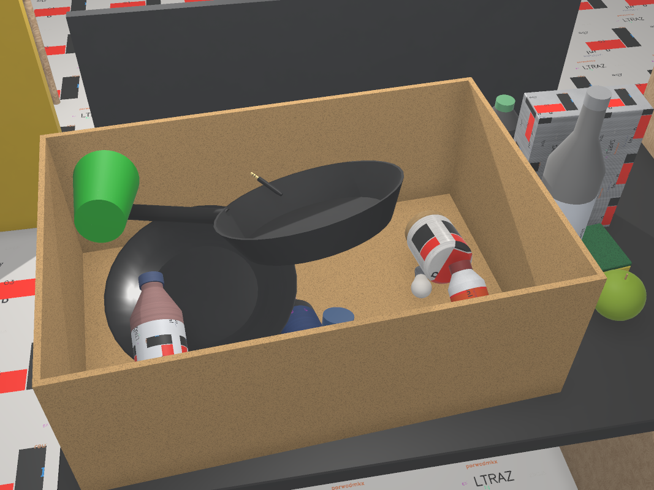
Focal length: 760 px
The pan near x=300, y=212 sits 39.6 in from the camera.
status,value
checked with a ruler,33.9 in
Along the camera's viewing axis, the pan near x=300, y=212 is 33.9 in out.
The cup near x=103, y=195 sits 30.1 in from the camera.
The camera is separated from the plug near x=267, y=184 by 34.2 in.
